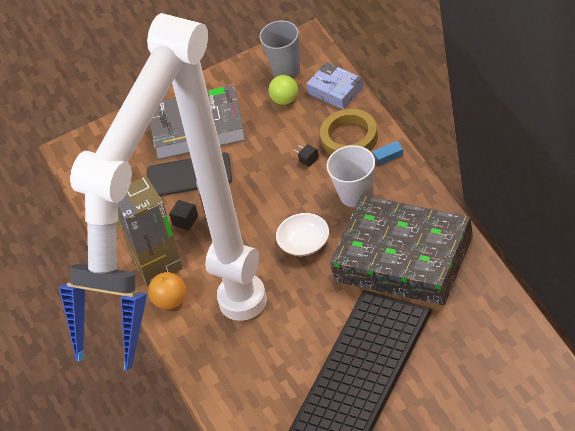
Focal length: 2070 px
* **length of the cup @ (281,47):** 0.1 m
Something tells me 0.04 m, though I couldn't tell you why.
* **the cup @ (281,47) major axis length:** 0.1 m
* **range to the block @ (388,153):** 3.85 m
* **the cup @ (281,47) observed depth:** 3.95 m
